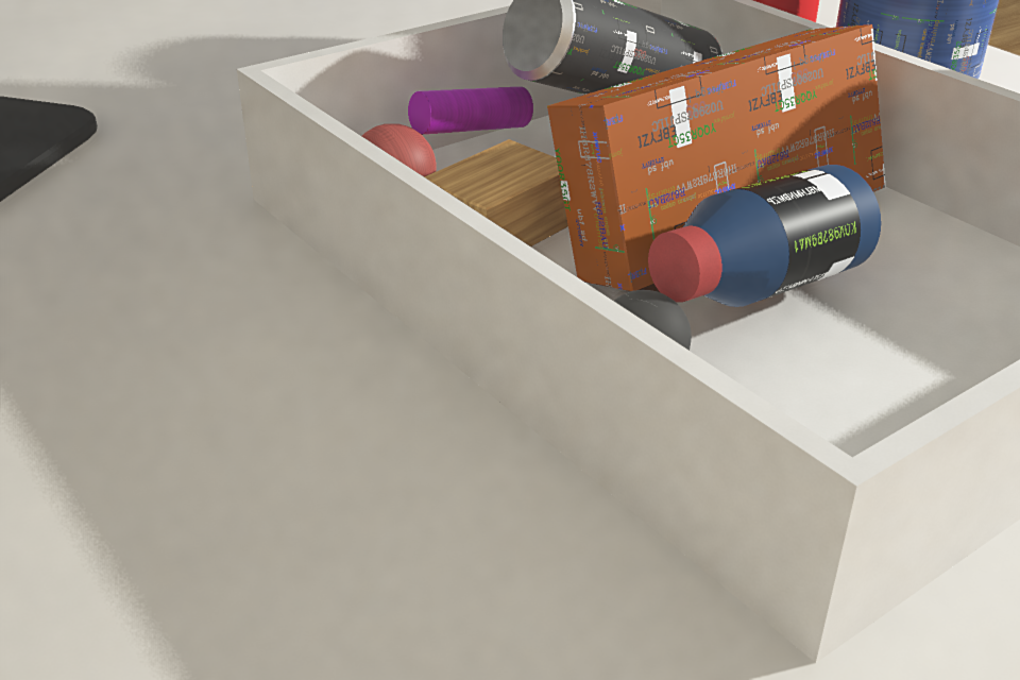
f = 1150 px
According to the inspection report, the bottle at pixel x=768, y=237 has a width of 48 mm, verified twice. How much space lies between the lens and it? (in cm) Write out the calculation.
Physical size ≈ 4.8 cm, as given
Edges: (746, 186), (782, 292)
Apparent size = sqrt((782 - 746)^2 + (292 - 186)^2) = 112 px
Distance = focal length * physical size / apparent size = 1150 * 4.8 / 112 = 49.3 cm
